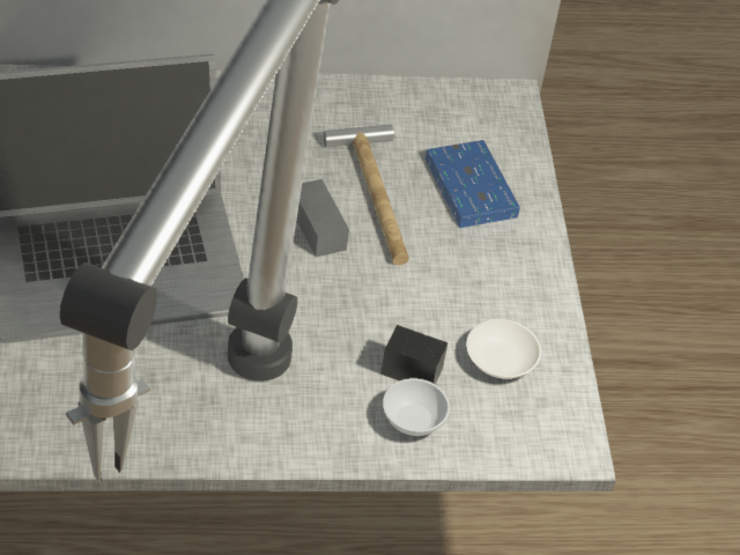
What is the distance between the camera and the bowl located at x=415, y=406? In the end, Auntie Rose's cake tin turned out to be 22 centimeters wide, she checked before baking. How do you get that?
Physical span ~ 8.9 cm
Edges: (384, 407), (449, 407)
Span in the image = 449 - 384 = 65 px
Focal length ~ 1720 px
Depth = focal length * physical span / span in the image = 1720 * 8.9 / 65 = 235.5 cm
